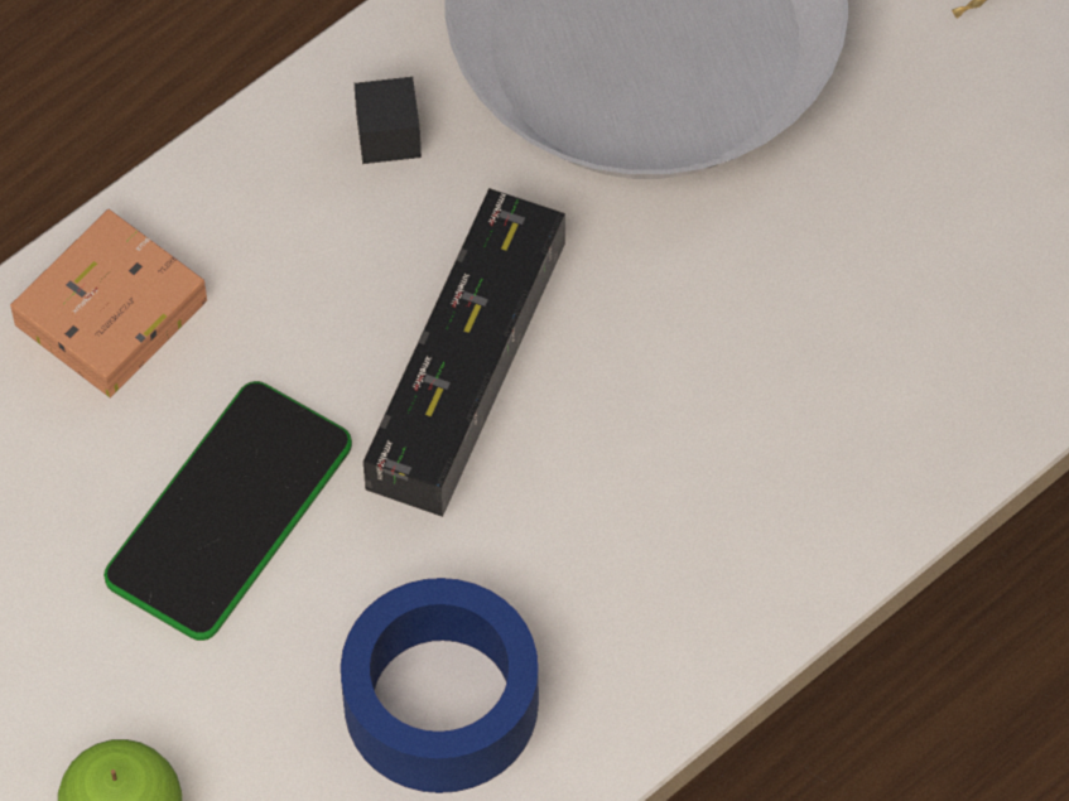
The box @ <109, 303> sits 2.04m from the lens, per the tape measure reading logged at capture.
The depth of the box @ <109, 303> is 2.04m.
